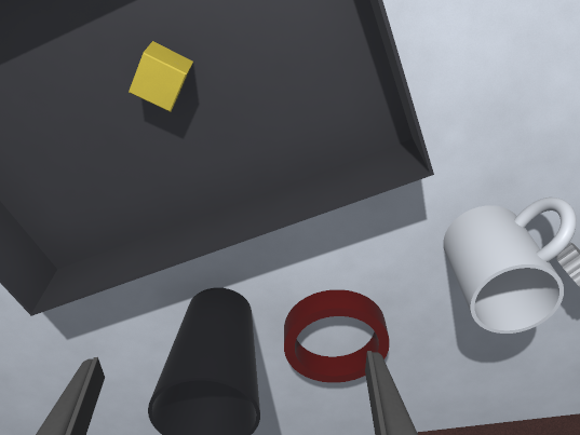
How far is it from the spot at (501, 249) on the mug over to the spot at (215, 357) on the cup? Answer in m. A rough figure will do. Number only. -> 0.22
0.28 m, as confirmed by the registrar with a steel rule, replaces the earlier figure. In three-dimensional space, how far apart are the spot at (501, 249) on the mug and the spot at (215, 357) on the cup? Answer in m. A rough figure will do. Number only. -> 0.28
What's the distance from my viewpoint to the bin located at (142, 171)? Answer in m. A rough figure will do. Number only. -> 0.5
